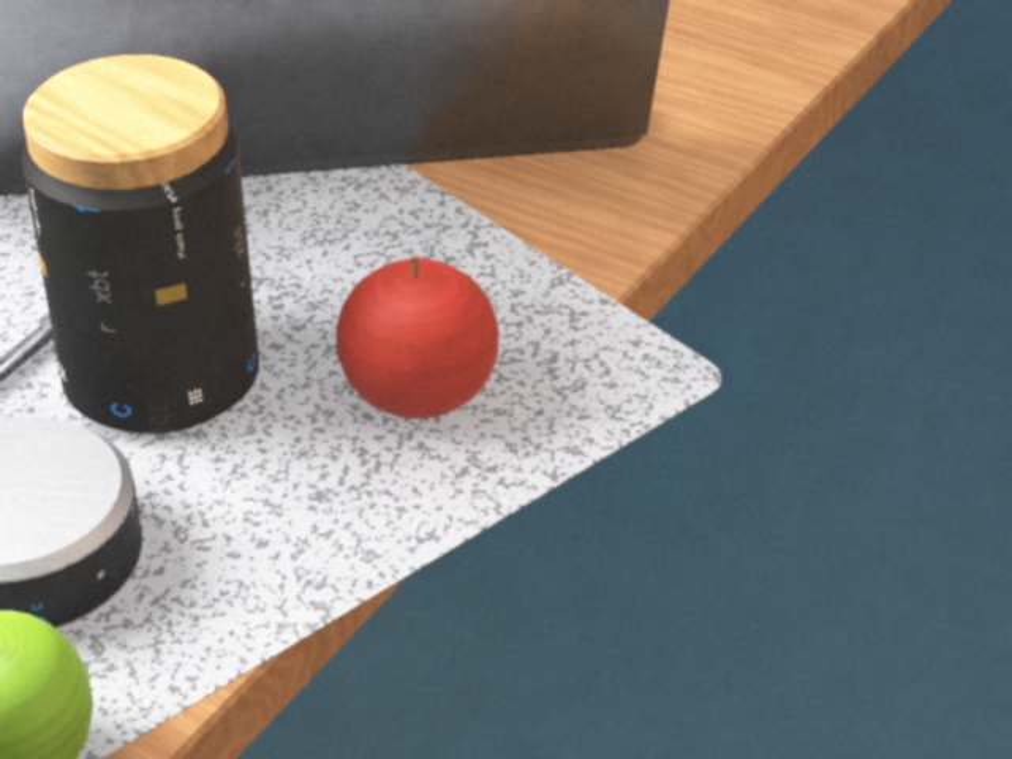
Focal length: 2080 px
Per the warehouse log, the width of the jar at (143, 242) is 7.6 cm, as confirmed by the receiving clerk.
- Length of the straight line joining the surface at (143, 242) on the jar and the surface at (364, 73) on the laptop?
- It comes to 18.6 cm.
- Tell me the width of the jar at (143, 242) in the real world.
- 7.6 cm wide.
